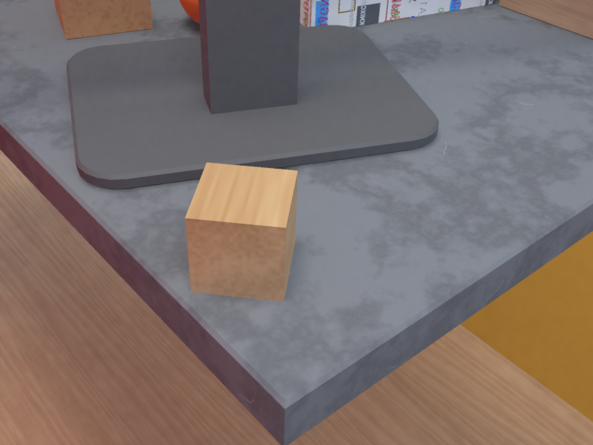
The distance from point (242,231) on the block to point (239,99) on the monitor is 157 mm.
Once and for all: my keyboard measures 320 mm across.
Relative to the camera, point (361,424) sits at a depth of 1271 mm.
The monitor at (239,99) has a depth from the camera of 448 mm.
